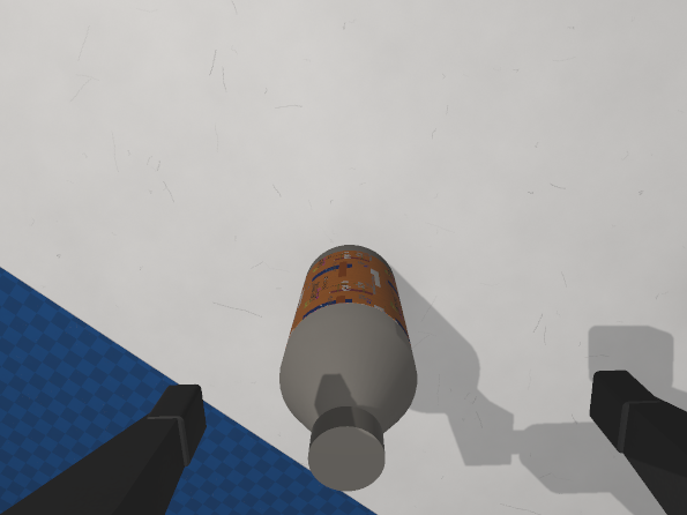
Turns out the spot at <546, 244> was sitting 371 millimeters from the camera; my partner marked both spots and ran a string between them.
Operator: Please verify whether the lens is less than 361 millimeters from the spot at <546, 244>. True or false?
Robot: False
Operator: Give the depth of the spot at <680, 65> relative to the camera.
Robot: It's 332 millimeters away.
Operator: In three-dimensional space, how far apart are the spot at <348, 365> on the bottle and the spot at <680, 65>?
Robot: 312 millimeters
